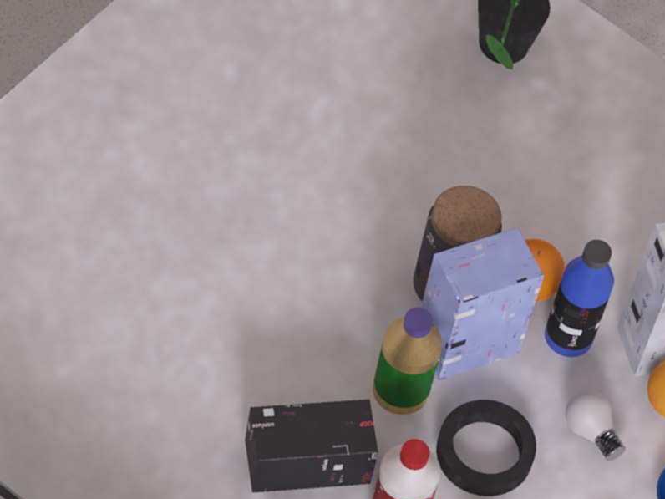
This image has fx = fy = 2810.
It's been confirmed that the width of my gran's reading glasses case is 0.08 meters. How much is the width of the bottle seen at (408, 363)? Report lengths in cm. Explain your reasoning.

Depth ≈ 297.7 cm
Opposite edges: (380, 353), (436, 367)
Span in pixels = √((436 − 380)² + (367 − 353)²) = 58 px
Actual span = depth × span in pixels / focal length = 297.7 × 58 / 2810 = 6.1 cm
